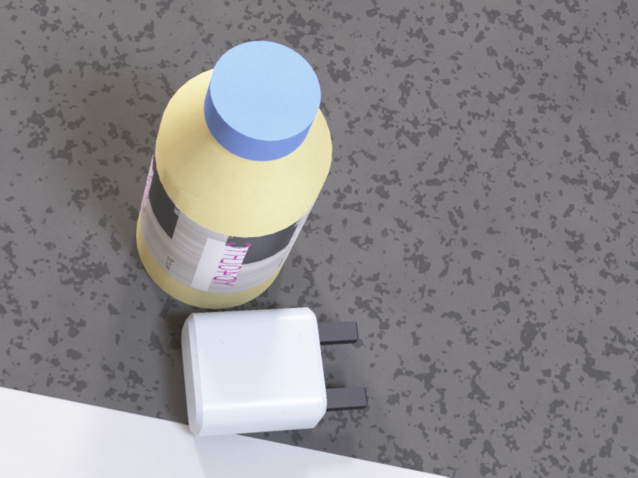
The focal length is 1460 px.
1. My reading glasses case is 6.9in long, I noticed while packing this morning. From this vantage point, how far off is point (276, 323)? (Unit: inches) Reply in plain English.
Roughly 17.9in from the viewpoint.
